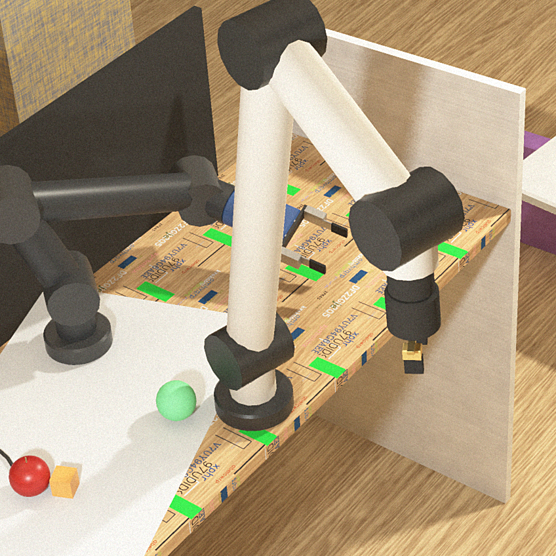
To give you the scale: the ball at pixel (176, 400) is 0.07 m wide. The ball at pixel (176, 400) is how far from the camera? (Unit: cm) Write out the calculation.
Actual span = 7.0 cm (from the question)
Edge pixels: (155, 400), (196, 400)
Span in the image = 196 - 155 = 41 px
Focal length: about 1610 px
Depth = focal length * actual span / span in the image = 1610 * 7.0 / 41 = 274.9 cm
